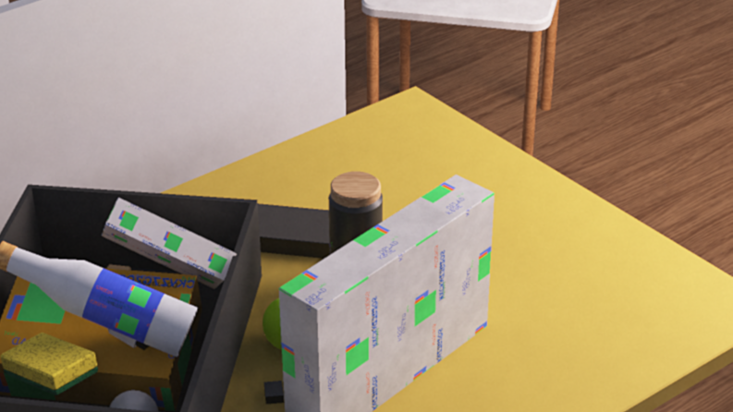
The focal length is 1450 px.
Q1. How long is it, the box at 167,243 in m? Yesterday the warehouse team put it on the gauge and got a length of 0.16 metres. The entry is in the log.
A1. 0.16 metres.

